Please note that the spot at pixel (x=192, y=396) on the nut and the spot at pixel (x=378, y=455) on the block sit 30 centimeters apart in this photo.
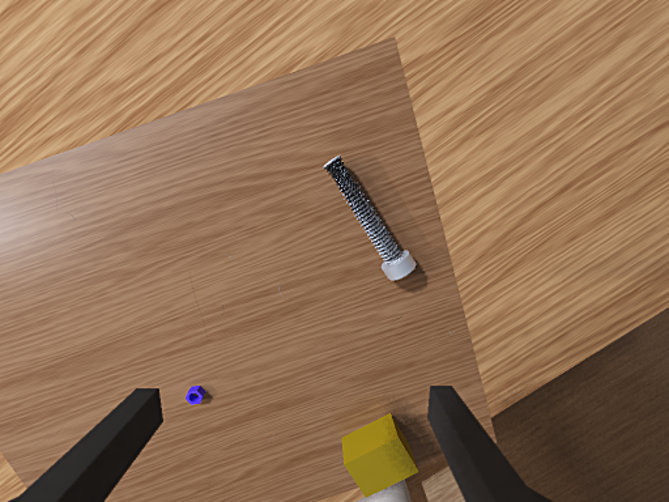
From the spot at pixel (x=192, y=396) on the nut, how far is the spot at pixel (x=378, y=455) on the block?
30 centimeters
